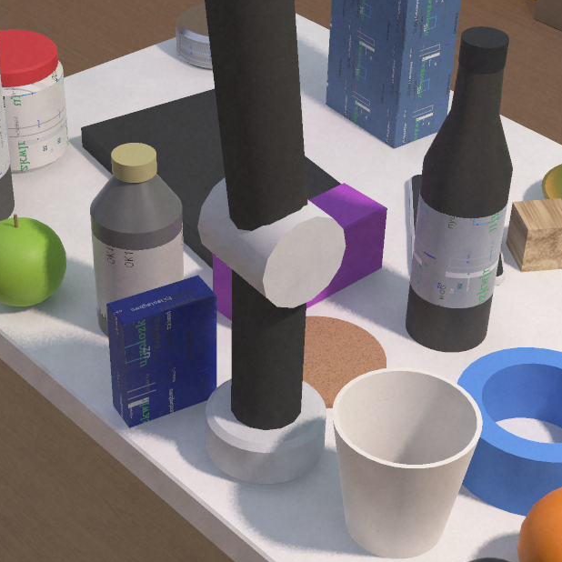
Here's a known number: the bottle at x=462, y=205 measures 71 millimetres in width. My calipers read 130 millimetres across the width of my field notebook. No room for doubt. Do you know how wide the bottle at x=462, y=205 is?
71 millimetres
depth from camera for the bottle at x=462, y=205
1068 millimetres
